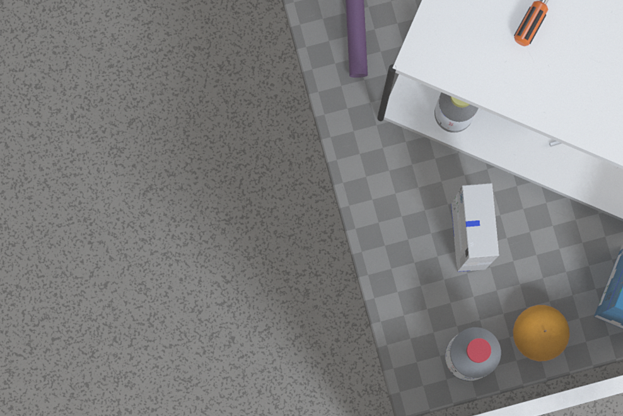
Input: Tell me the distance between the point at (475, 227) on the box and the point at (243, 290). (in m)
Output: About 0.94 meters, straight-line.
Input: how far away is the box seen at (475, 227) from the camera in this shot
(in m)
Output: About 2.3 meters from the camera.
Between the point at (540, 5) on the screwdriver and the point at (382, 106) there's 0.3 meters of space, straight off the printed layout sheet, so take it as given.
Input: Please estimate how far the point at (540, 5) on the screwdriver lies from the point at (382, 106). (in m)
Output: It's 0.3 meters, as stated.
